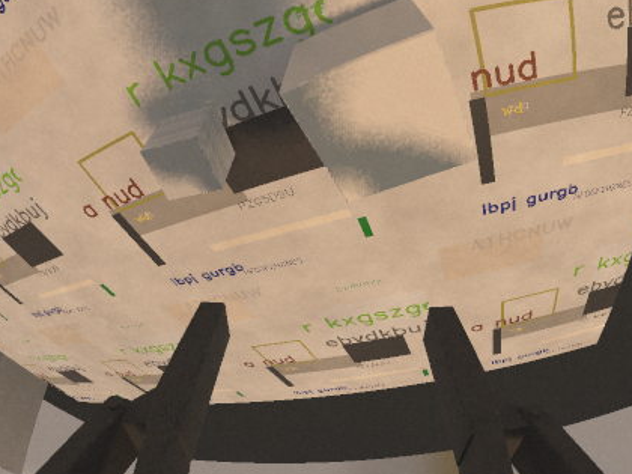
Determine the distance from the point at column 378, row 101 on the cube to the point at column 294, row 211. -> 0.134 m
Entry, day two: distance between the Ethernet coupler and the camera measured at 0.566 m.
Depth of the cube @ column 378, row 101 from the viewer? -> 0.137 m
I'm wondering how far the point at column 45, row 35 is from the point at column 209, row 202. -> 0.155 m
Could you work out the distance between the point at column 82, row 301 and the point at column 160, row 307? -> 0.099 m
